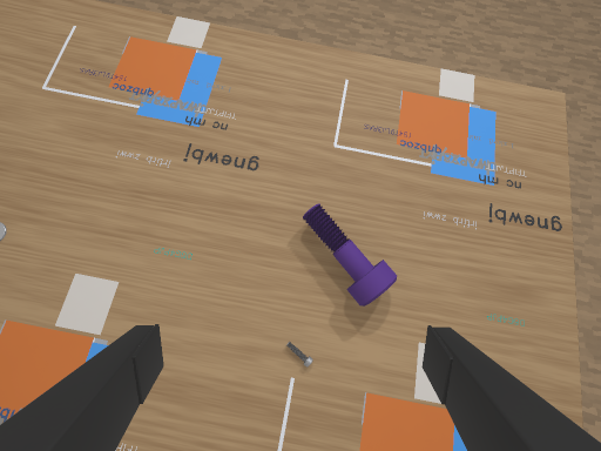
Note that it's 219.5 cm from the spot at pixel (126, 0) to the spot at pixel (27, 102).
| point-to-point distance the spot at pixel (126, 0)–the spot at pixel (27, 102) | 219.5 cm |
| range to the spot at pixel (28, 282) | 36.1 cm |
